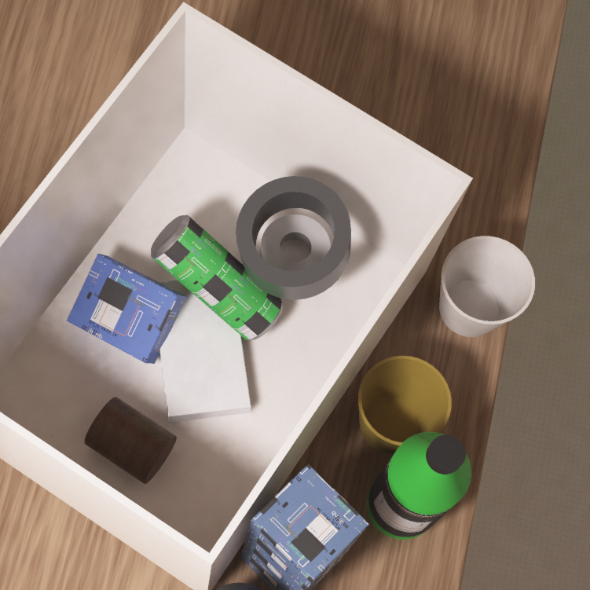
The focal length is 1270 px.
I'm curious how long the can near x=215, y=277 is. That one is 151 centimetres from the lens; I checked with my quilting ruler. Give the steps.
Distance from the camera = 151.0 cm (your figure)
Edge pixels: (162, 229), (270, 327)
Size in the image = √((270 − 162)² + (327 − 229)²) = 146 px
True size = distance from the camera × size in the image / focal length = 151.0 × 146 / 1270 = 17.4 cm
